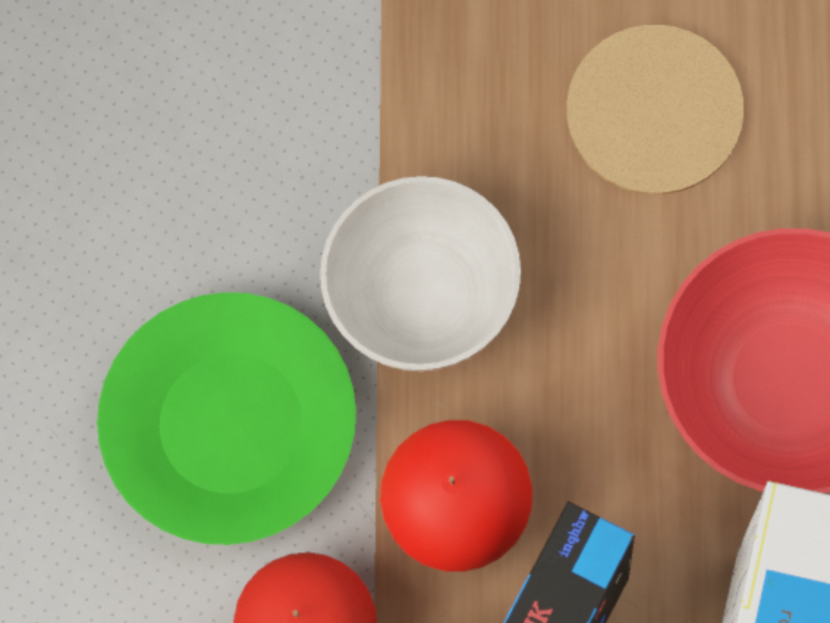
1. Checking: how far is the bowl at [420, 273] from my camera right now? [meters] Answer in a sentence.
The depth is 1.29 m.
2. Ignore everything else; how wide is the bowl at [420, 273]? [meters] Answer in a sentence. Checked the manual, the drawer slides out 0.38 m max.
I'd estimate 0.11 m.
